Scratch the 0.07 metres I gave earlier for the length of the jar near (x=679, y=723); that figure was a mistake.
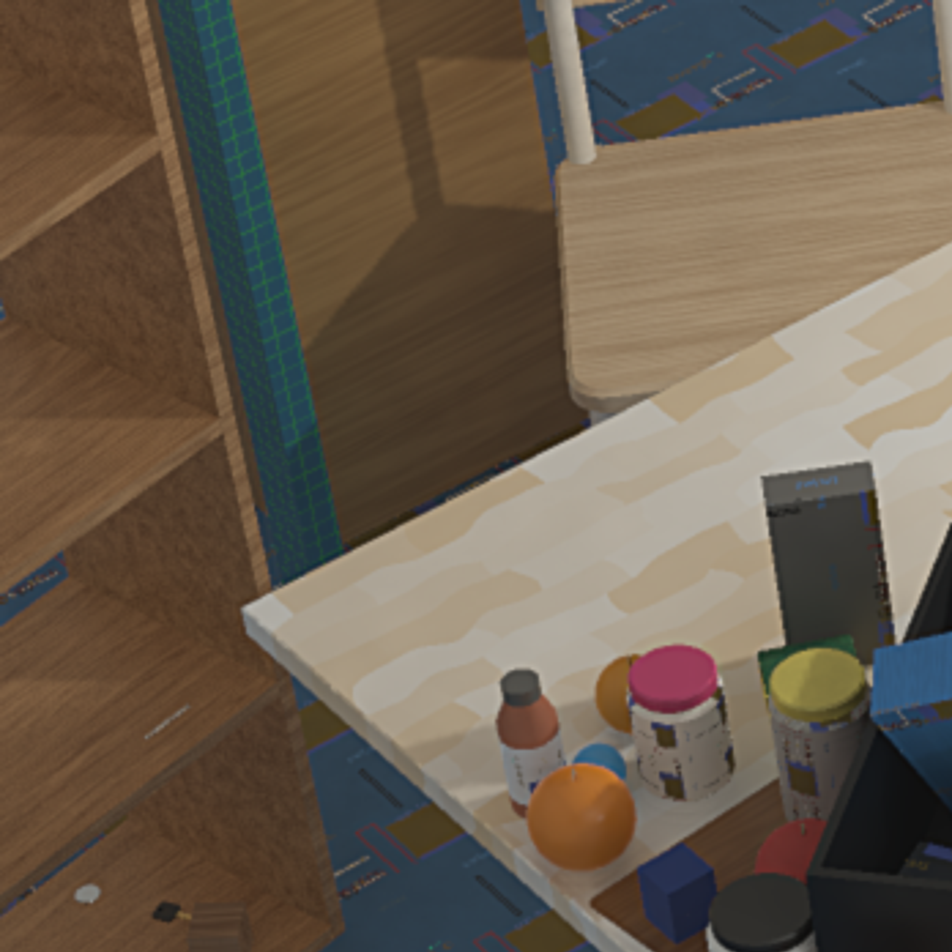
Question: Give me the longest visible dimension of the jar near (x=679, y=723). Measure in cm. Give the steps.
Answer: Depth ≈ 447.3 cm
Edge pixels: (667, 645), (692, 799)
Size in the image = √((692 - 667)² + (799 - 645)²) = 156 px
Focal length ≈ 5920 px
Real size = depth · size in the image / focal length = 447.3 · 156 / 5920 = 11.8 cm
